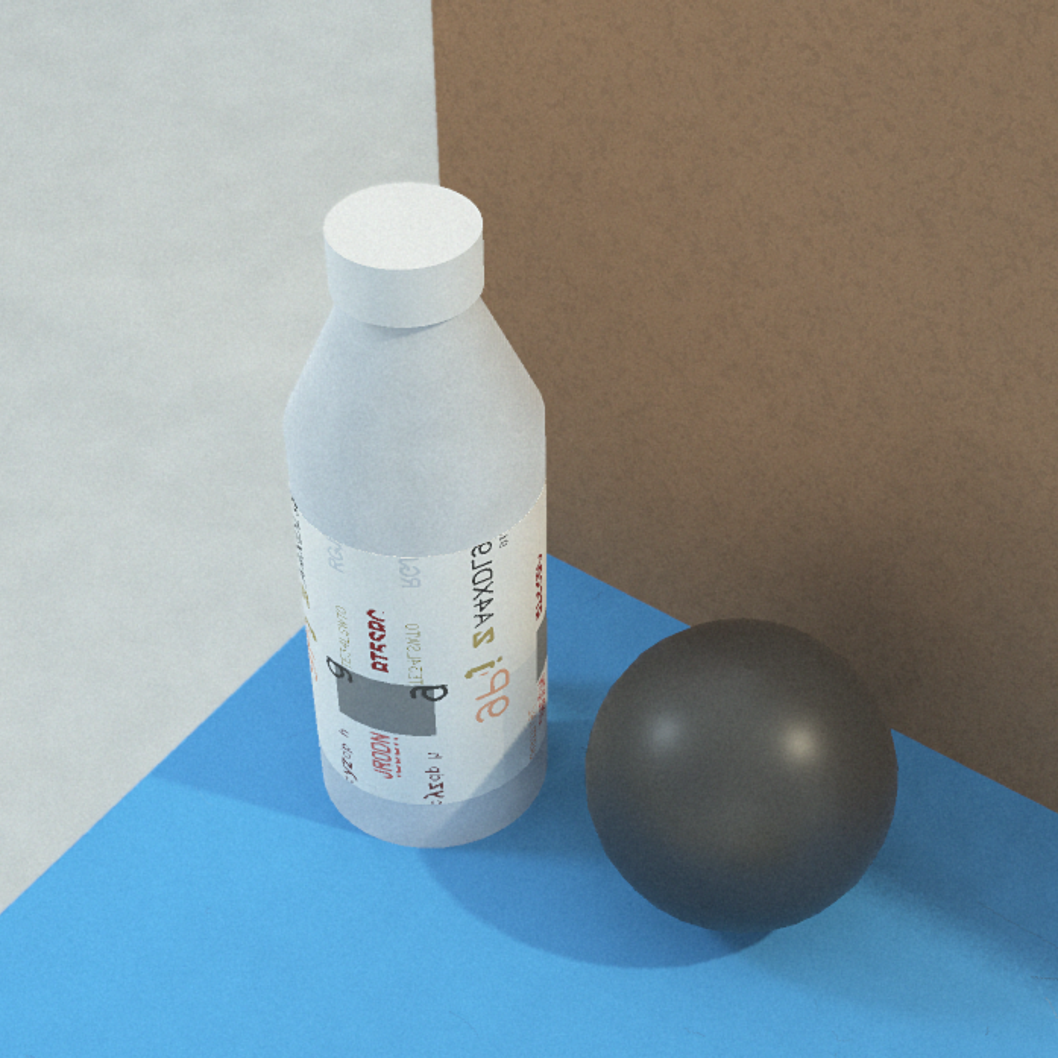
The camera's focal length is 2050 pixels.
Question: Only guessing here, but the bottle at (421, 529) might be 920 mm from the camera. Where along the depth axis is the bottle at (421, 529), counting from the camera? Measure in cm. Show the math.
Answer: True size ≈ 5.1 cm
Endpoints: (293, 518), (544, 512)
Size in pixels = sqrt((544 - 293)^2 + (518 - 512)^2) = 251 px
Depth = focal length * true size / size in pixels = 2050 * 5.1 / 251 = 41.7 cm
